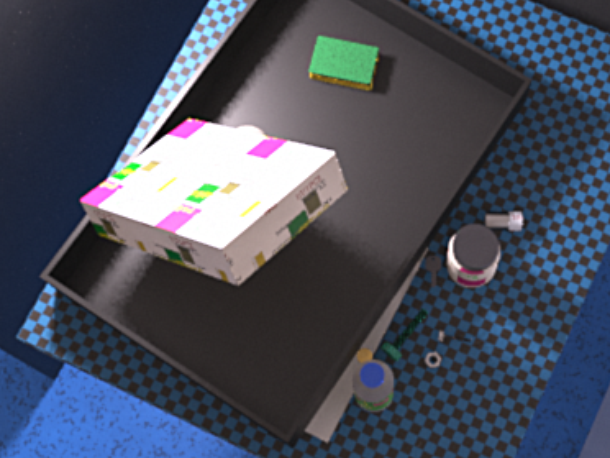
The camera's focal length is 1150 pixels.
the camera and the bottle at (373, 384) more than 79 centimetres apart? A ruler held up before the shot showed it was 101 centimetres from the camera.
yes
